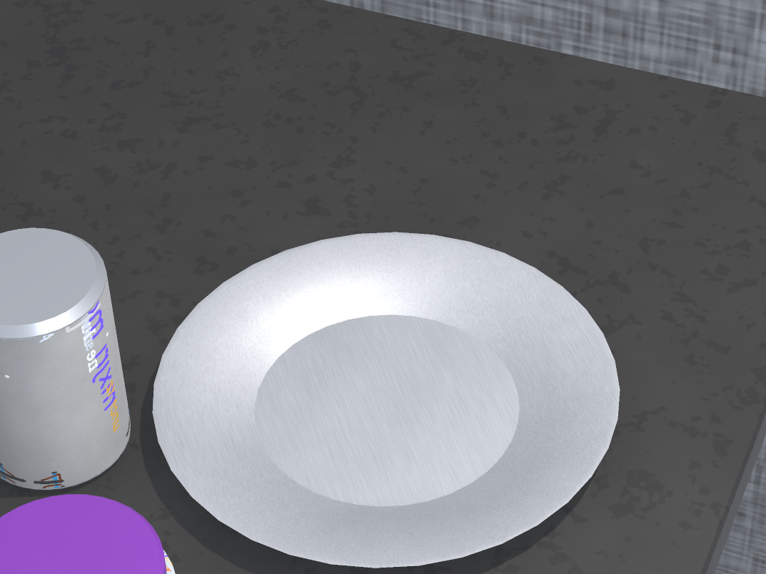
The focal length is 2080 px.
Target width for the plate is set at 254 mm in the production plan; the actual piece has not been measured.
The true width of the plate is 229 mm.
